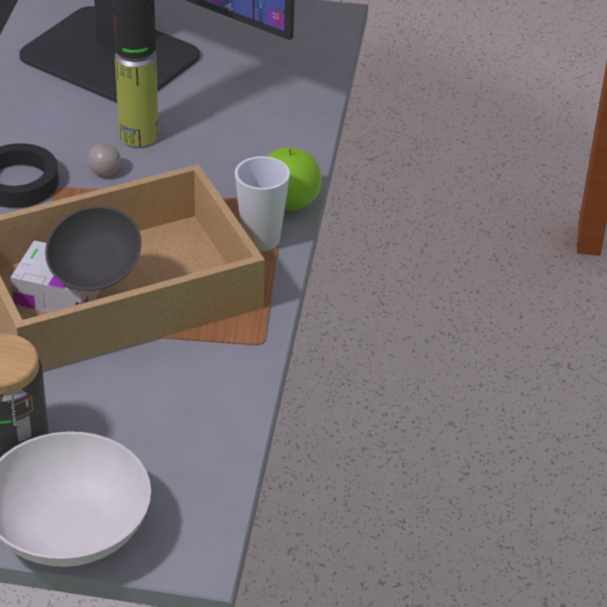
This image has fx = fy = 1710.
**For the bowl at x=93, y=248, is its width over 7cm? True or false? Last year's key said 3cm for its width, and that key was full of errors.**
true

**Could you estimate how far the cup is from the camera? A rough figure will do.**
It's 203cm away.

